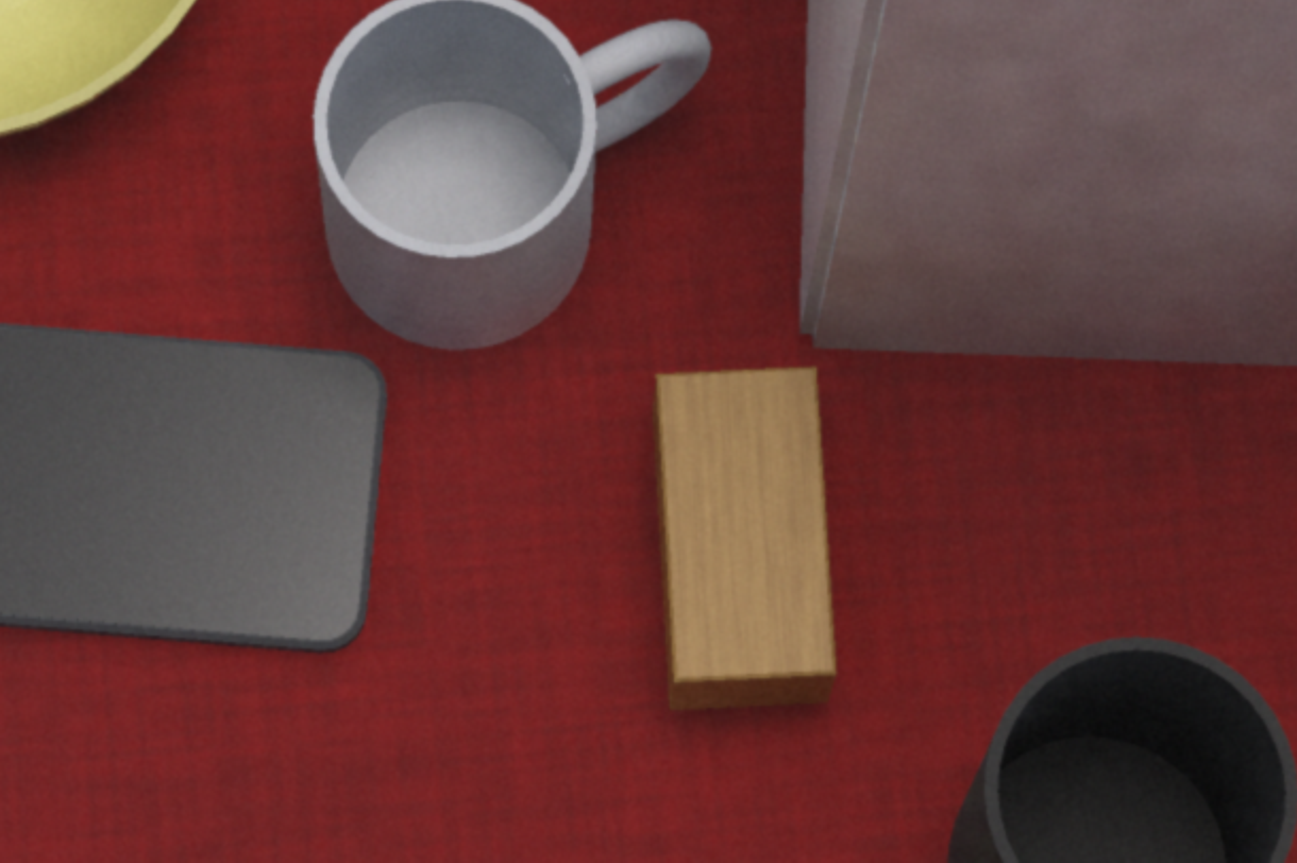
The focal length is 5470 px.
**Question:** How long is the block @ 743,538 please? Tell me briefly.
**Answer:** 0.08 meters.

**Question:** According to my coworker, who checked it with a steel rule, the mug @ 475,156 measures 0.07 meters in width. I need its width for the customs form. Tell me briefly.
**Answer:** No need to estimate: it's 0.07 meters.

